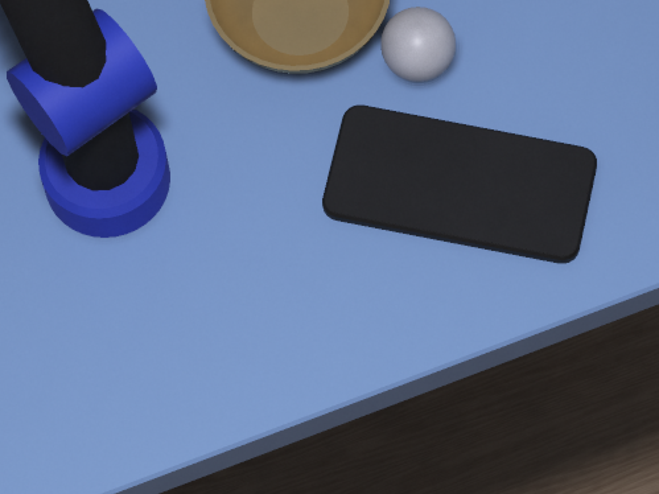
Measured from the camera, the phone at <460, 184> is 5.6 feet away.
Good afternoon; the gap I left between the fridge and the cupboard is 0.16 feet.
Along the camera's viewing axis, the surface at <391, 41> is 5.6 feet out.
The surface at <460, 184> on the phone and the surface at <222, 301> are 0.5 feet apart.
